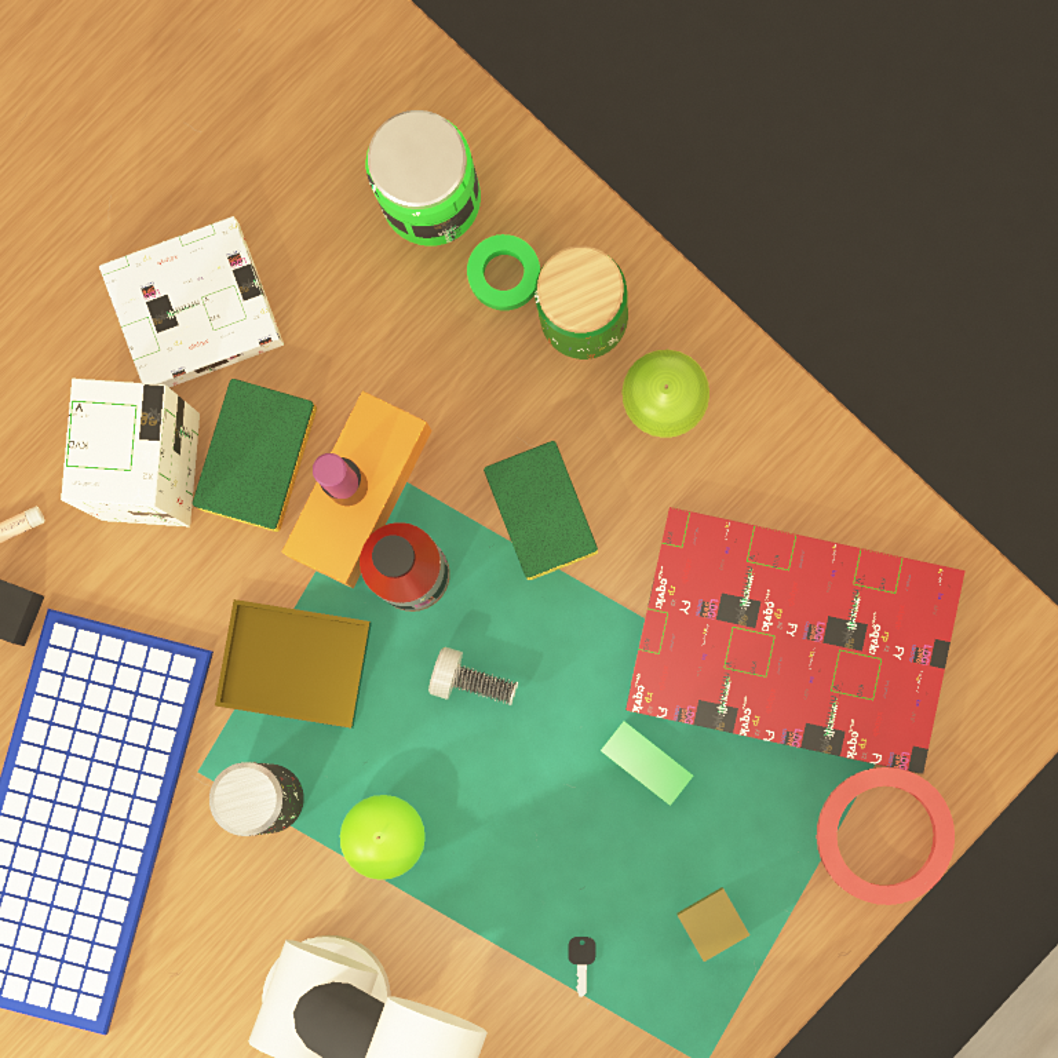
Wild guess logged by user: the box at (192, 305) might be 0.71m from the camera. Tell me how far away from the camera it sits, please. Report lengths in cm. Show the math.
Real size ≈ 11.1 cm
Endpoints: (123, 330), (259, 280)
Apparent size = sqrt((259 - 123)^2 + (330 - 280)^2) = 145 px
Focal length ≈ 2790 px
Depth = focal length * real size / apparent size = 2790 * 11.1 / 145 = 213.6 cm
